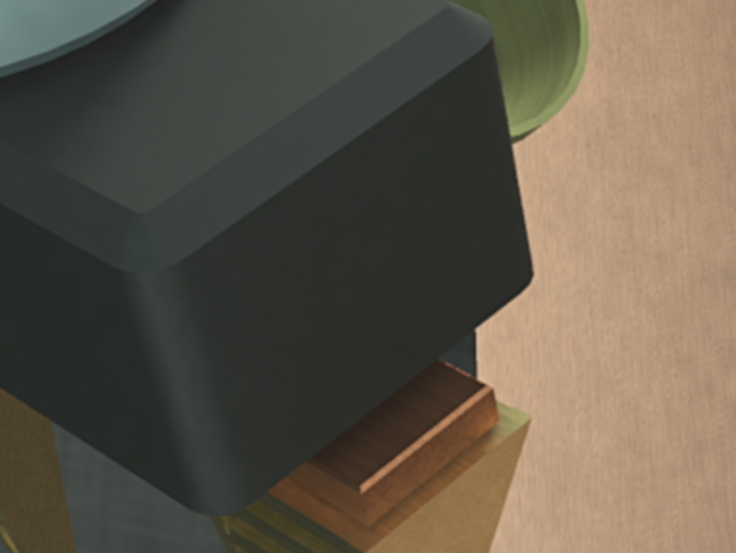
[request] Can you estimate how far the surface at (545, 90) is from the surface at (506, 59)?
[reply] 0.028 m
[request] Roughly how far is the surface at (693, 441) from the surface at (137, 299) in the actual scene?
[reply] 1.416 m
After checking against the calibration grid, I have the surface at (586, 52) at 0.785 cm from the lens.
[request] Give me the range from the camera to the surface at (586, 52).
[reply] 0.785 cm can't be right. It looks like about 0.785 m.
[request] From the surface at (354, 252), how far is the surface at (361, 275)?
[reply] 0.003 m
